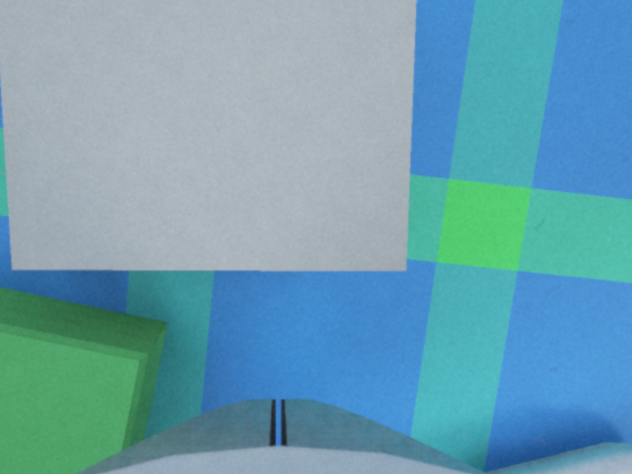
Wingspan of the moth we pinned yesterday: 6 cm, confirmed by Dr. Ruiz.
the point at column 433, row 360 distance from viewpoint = 13 cm.
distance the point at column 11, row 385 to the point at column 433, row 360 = 7 cm.
